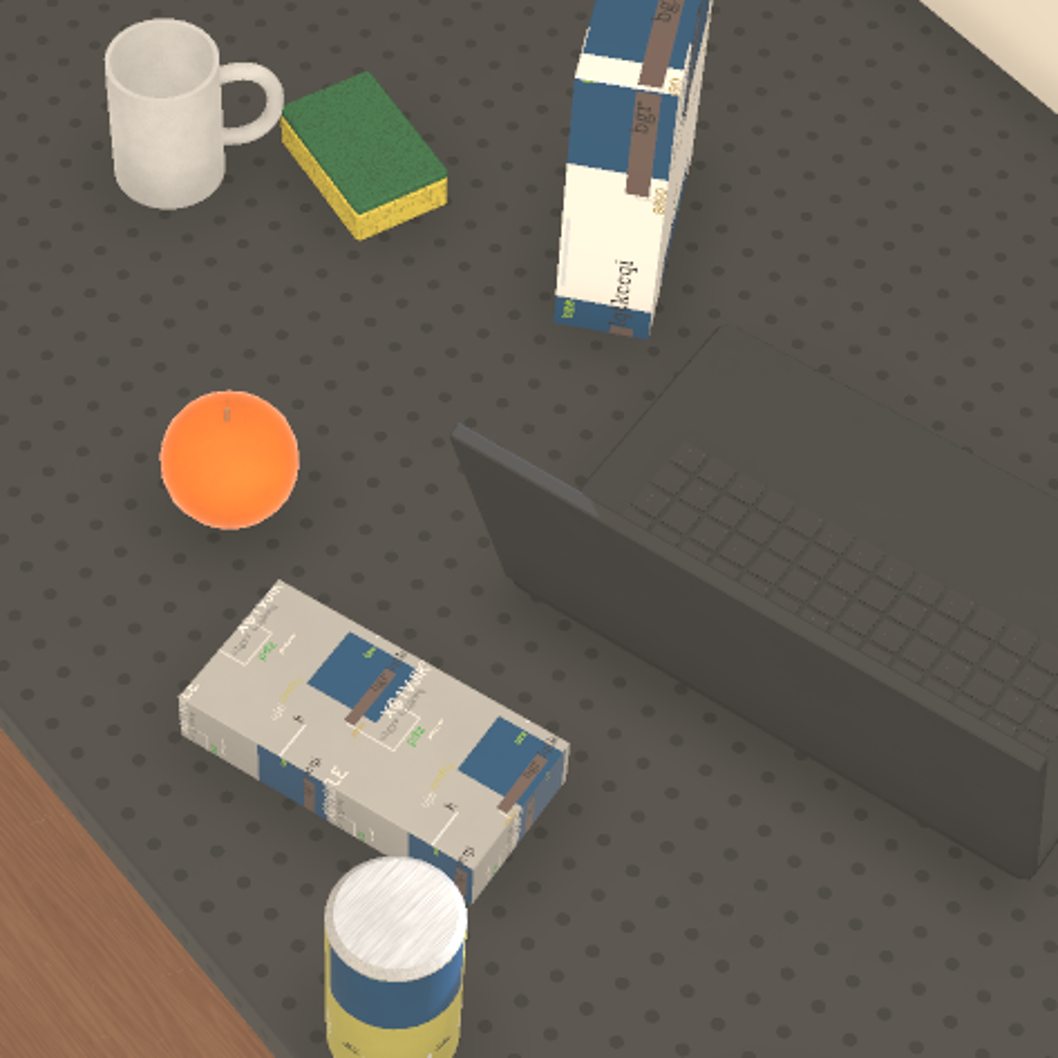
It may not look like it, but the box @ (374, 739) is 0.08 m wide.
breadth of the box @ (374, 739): 0.08 m
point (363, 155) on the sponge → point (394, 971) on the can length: 0.49 m
